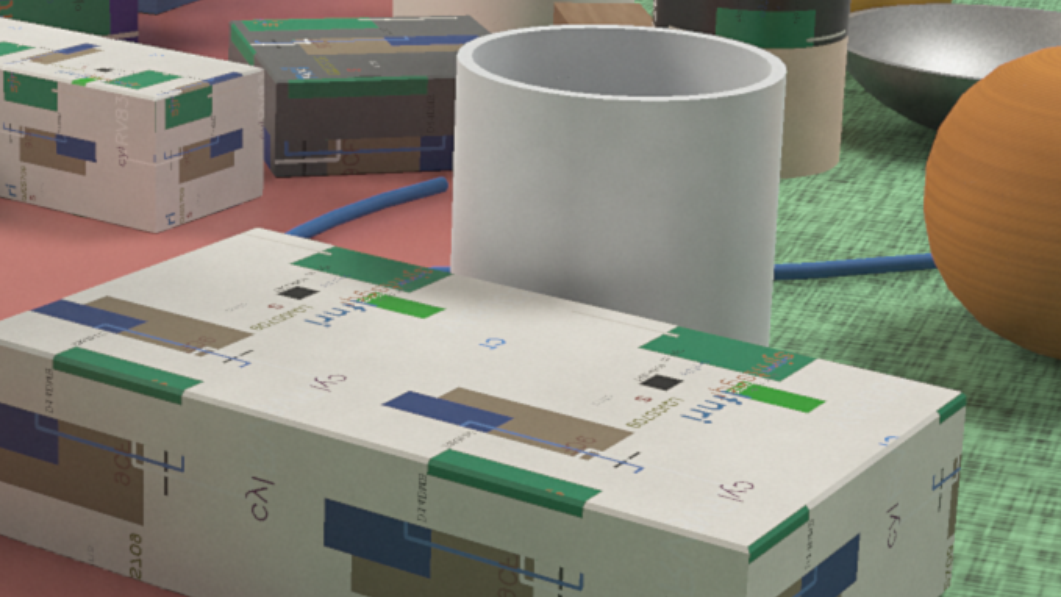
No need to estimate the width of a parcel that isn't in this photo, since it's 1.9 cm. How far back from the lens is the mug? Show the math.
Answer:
Physical span ≈ 6.9 cm
Edges: (453, 170), (777, 191)
Span in the image = √((777 - 453)² + (191 - 170)²) = 325 px
Focal length ≈ 2510 px
Distance from the camera = focal length × physical span / span in the image = 2510 × 6.9 / 325 = 53.3 cm
